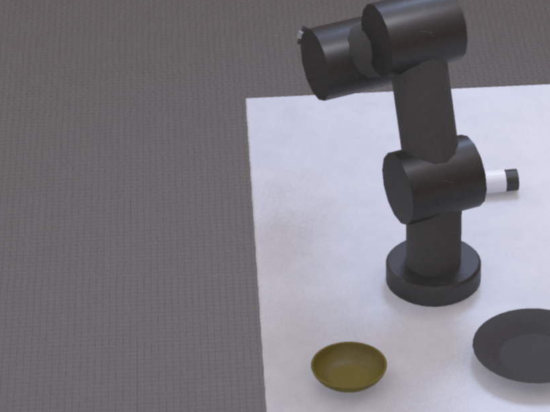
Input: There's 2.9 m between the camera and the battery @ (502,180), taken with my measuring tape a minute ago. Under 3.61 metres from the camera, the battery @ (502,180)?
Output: Yes.
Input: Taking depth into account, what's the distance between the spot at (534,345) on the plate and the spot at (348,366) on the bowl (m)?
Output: 0.2 metres.
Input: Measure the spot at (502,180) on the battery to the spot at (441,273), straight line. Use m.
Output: 0.21 metres.
